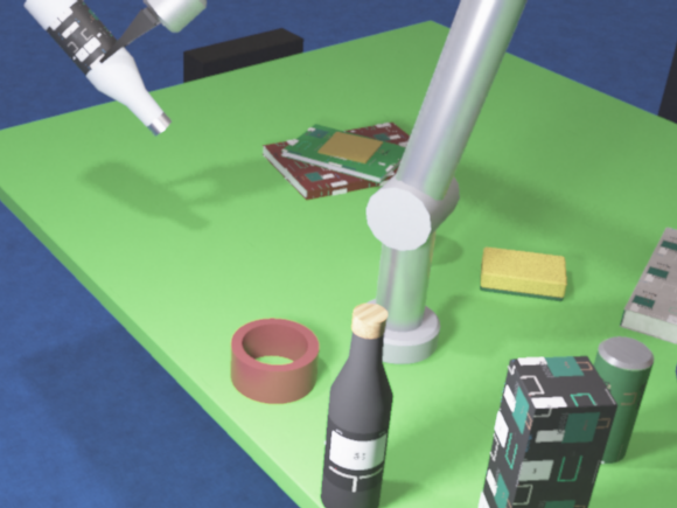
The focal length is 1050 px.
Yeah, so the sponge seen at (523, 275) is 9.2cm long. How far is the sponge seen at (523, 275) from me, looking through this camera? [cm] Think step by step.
Real size = 9.2 cm (your figure)
Opposite edges: (481, 269), (565, 279)
Size in pixels = sqrt((565 - 481)**2 + (279 - 269)**2) = 85 px
Depth = focal length * real size / size in pixels = 1050 * 9.2 / 85 = 113.6 cm
